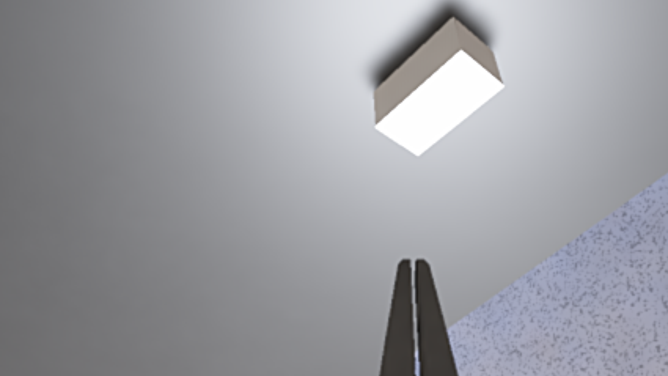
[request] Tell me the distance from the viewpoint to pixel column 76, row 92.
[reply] 220mm
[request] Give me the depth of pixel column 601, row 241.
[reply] 689mm
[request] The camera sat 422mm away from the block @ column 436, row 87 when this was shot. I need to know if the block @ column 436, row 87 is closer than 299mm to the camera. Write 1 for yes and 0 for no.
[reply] 0
